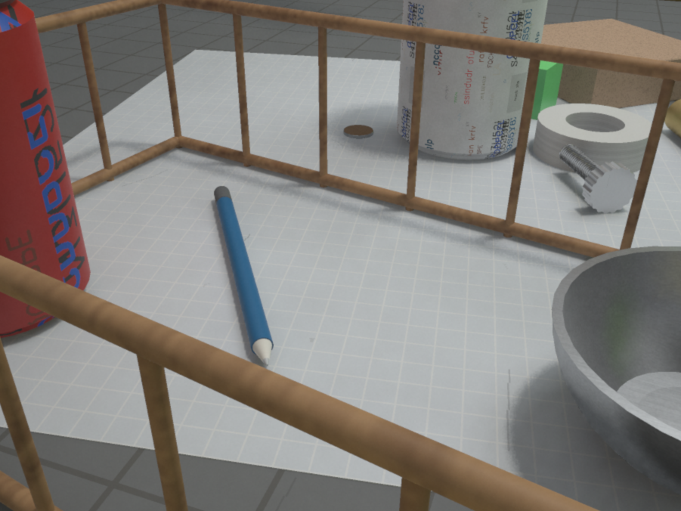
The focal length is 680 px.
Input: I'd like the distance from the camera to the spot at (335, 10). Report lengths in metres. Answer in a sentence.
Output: The spot at (335, 10) has a depth from the camera of 0.718 meters.
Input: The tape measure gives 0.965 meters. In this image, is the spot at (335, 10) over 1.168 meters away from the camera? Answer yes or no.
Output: No
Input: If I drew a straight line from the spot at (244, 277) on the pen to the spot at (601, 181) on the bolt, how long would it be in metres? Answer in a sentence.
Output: Going straight from the spot at (244, 277) on the pen to the spot at (601, 181) on the bolt covers 0.234 meters.
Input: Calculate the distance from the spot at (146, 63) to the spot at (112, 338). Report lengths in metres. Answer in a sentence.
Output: Measured point to point, the spot at (146, 63) and the spot at (112, 338) are 0.643 meters apart.
